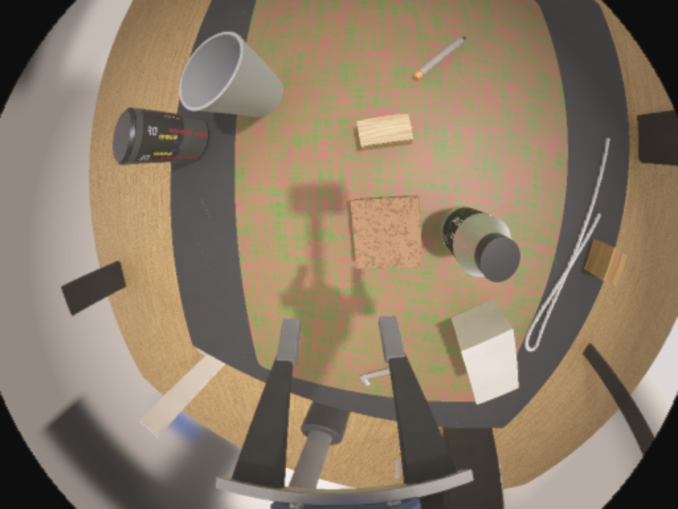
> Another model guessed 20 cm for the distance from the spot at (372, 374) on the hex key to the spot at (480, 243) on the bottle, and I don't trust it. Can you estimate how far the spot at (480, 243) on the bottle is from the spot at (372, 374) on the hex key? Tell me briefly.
Roughly 24 cm in a straight line.
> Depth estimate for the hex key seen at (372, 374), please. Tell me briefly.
That's 28.5 cm.
